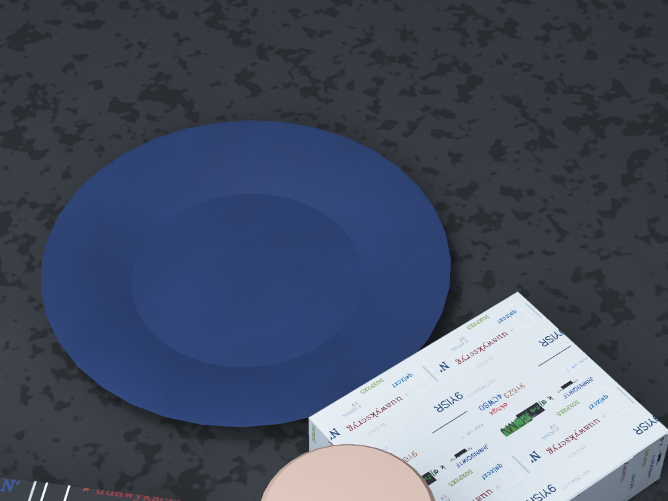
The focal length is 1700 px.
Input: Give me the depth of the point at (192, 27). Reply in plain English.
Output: 99.3 cm or so.
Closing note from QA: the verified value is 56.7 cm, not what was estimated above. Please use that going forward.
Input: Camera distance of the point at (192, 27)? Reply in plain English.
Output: Depth: 56.7 cm.
